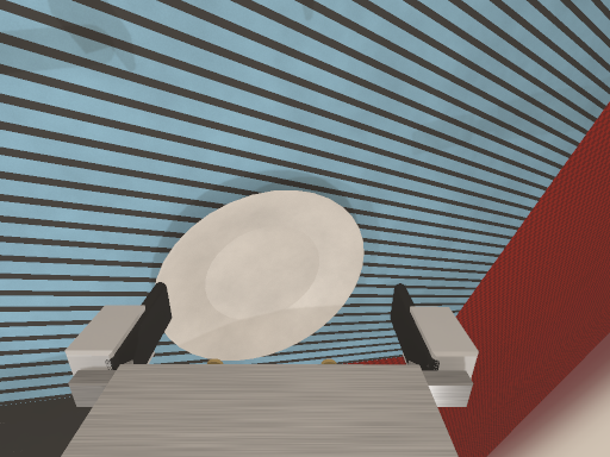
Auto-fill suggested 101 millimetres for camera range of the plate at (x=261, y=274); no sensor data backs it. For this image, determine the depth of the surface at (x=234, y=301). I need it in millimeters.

Roughly 357 millimetres.

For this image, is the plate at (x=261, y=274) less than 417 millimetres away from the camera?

Yes.

